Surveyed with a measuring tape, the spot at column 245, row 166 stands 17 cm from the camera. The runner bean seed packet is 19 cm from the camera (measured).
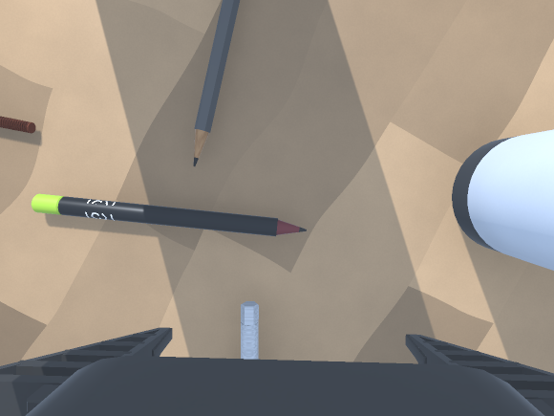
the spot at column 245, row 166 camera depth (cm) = 17
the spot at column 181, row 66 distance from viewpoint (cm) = 16.5
